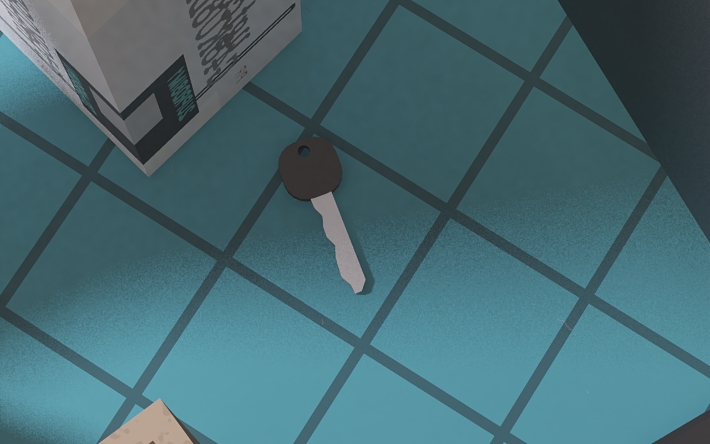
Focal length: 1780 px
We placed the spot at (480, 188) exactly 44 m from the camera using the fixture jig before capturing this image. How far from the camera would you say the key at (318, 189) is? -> It's 0.572 m away.
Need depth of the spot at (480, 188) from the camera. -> About 0.576 m, going by the photo. Is 44 m a typo?
